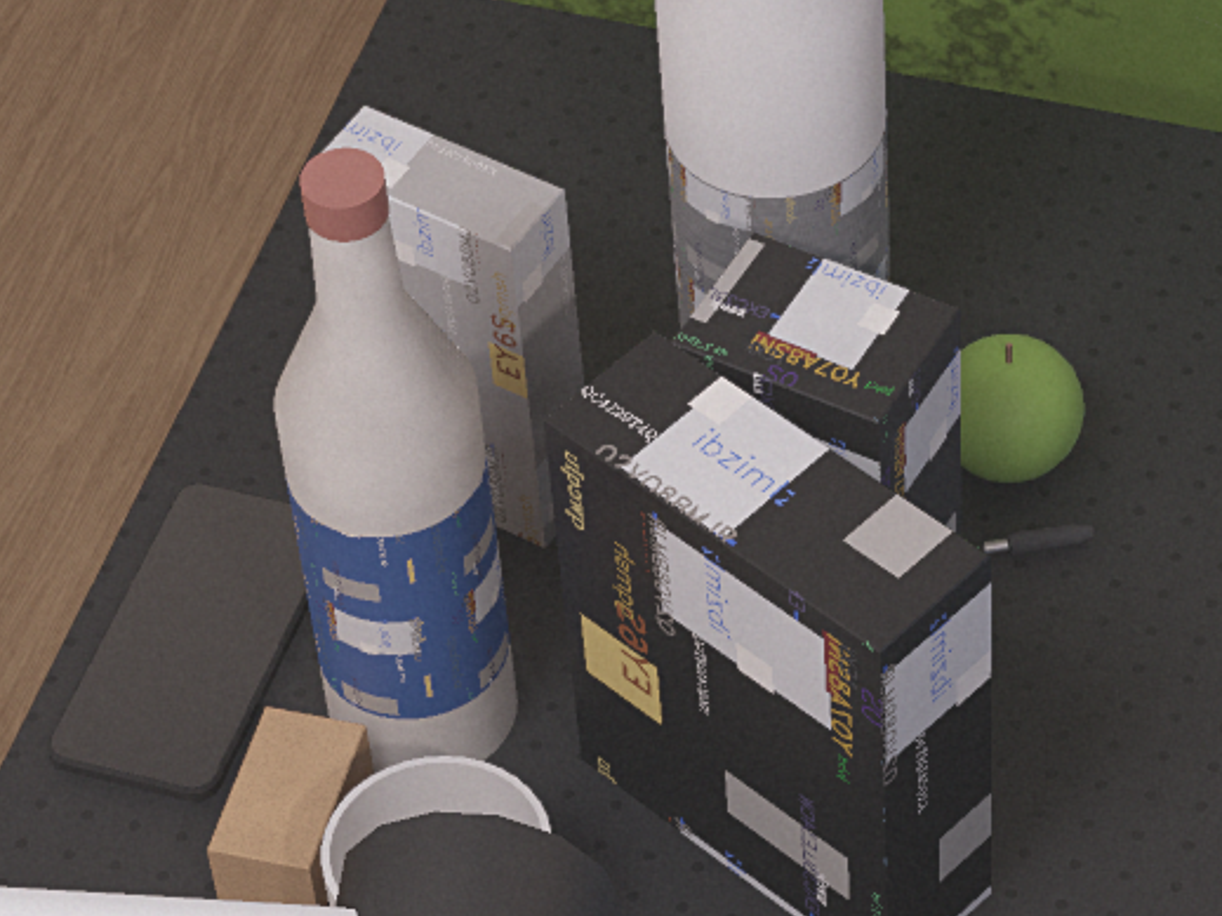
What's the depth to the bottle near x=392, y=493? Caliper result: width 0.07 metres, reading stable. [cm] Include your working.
Physical span ≈ 7.0 cm, as given
Edges: (285, 470), (483, 444)
Span in pixels = sqrt((483 - 285)^2 + (470 - 444)^2) = 200 px
Focal length ≈ 4700 px
Depth = focal length * physical span / span in pixels = 4700 * 7.0 / 200 = 164.5 cm
